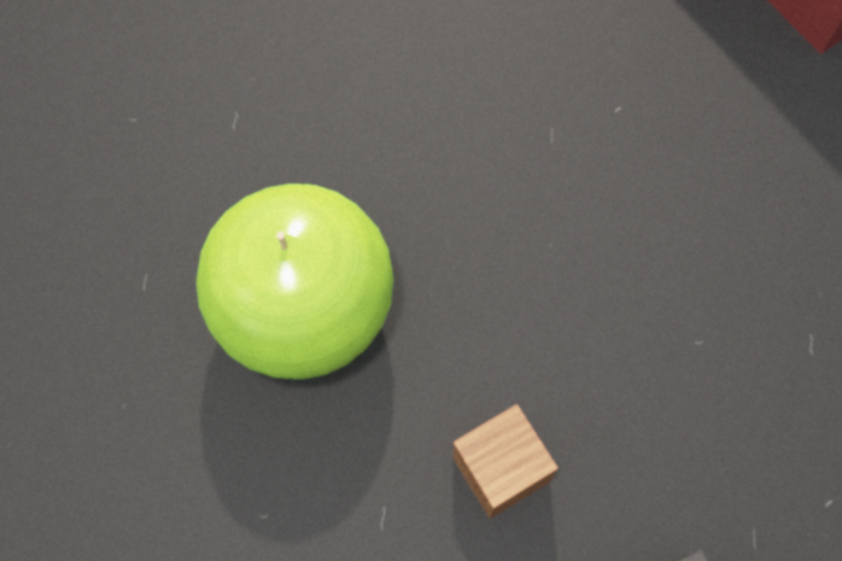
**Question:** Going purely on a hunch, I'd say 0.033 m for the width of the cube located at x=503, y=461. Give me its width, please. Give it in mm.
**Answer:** 28 mm.

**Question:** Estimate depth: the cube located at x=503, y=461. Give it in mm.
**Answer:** 372 mm.

